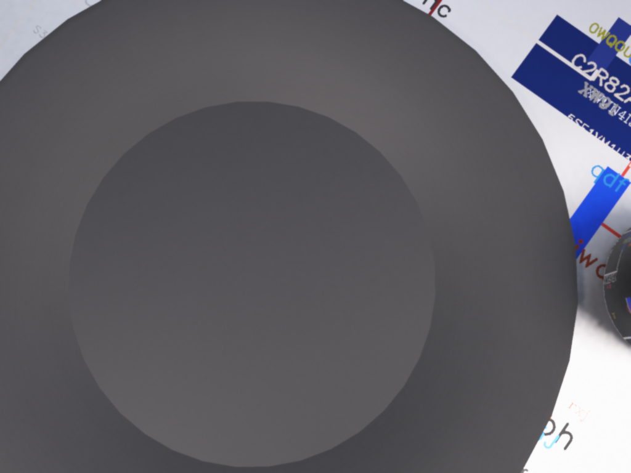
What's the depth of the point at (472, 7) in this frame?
46.7 cm.
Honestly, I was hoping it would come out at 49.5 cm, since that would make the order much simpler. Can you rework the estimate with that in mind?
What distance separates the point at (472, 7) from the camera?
46.7 cm.
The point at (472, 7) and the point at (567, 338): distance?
15 cm.
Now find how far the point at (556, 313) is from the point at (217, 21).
18.7 cm.
